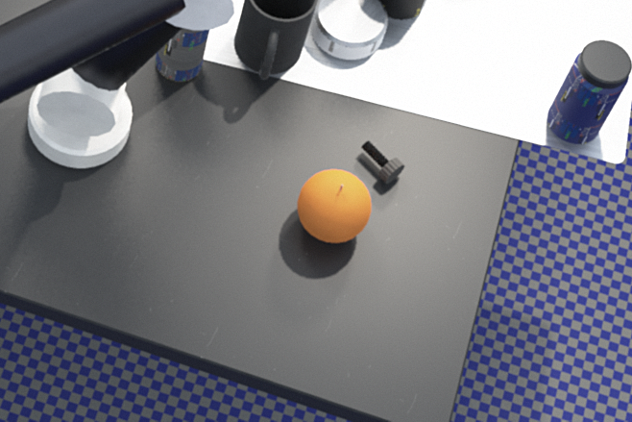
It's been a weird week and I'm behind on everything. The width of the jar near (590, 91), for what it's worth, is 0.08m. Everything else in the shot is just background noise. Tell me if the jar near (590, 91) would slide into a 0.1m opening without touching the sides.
yes
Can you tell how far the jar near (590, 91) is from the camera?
It's 2.92m away.
